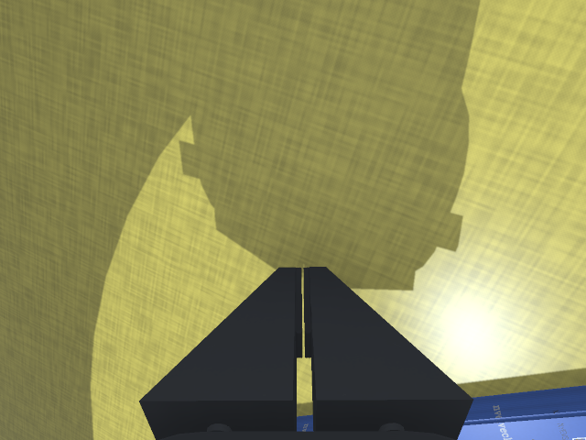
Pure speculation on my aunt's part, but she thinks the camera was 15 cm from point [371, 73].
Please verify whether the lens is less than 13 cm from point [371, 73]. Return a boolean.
true
